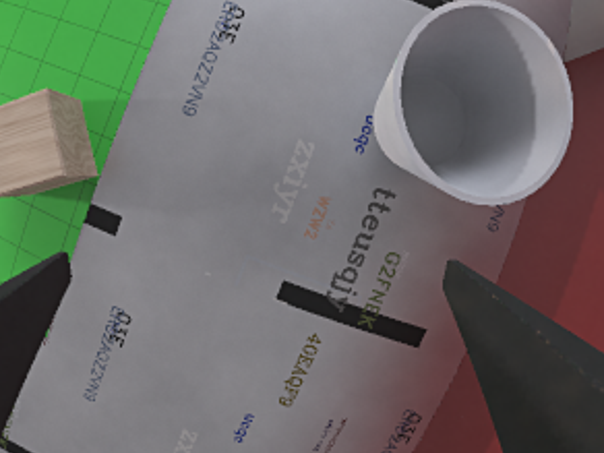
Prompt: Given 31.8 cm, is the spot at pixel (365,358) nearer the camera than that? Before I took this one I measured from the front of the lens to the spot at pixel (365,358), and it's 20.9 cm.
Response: yep

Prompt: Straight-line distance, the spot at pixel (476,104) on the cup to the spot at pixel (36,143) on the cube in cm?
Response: 17.7 cm

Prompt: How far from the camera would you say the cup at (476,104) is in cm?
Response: 18.4 cm

